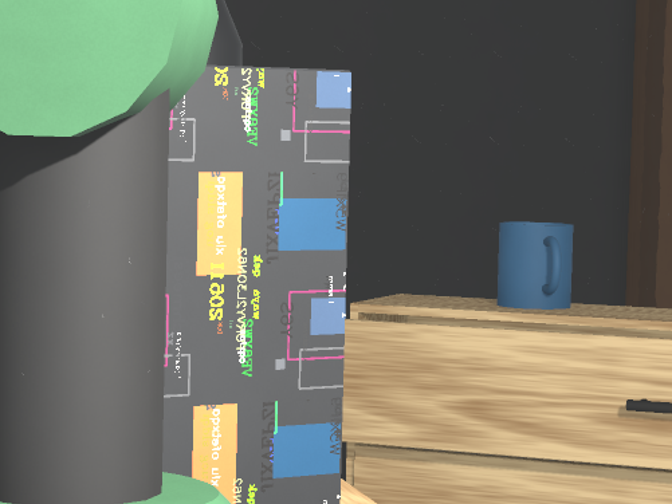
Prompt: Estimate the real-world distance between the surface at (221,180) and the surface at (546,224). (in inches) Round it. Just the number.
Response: 67

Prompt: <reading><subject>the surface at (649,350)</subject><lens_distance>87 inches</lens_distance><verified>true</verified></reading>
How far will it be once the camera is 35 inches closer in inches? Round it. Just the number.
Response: 52

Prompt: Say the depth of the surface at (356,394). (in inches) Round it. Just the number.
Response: 92

